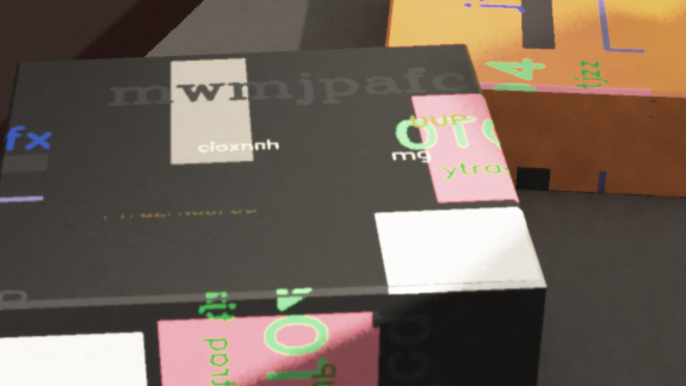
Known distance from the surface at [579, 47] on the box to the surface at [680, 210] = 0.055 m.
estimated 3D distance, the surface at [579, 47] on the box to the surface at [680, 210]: 0.055 m
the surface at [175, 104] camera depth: 0.369 m
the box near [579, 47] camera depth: 0.463 m
